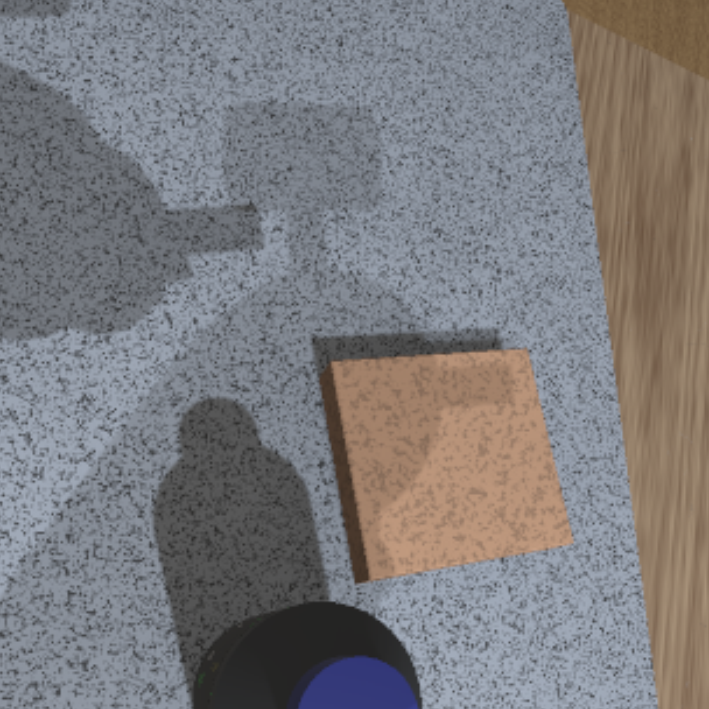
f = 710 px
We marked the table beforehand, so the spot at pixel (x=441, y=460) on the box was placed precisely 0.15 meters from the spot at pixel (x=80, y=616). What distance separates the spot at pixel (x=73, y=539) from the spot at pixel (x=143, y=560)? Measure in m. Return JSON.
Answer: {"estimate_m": 0.03}
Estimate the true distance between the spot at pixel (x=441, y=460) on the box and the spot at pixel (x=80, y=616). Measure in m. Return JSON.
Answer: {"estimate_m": 0.15}
